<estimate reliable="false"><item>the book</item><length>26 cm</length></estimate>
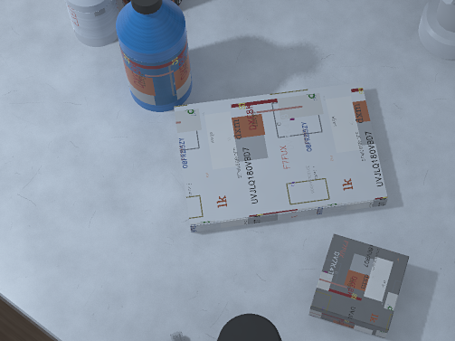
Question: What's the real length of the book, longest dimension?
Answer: around 20.6 cm

